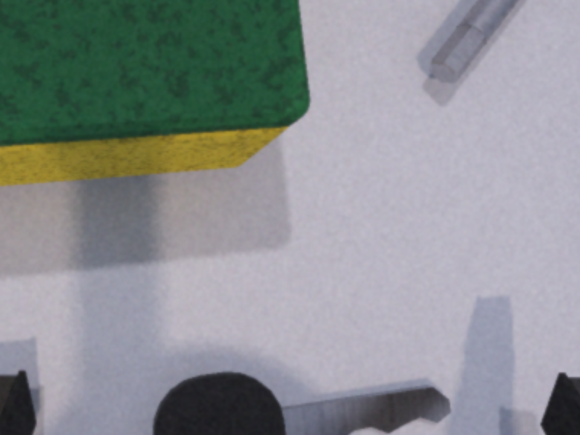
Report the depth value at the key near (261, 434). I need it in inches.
4.6
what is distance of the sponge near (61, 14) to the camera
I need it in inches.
3
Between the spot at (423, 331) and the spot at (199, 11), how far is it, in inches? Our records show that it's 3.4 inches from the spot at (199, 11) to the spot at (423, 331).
3.4
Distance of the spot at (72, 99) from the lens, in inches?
3.3
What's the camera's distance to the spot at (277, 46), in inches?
3.6
